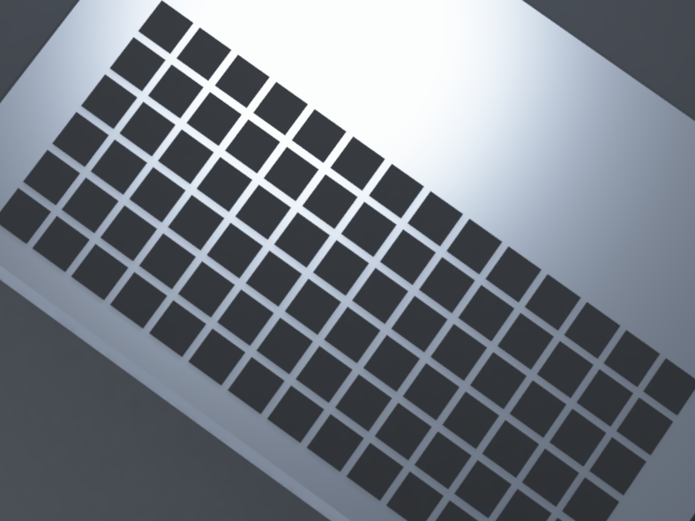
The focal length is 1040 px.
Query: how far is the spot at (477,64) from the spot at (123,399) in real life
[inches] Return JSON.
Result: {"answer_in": 8}
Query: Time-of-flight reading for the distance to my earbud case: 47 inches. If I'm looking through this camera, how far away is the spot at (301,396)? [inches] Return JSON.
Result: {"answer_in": 16}
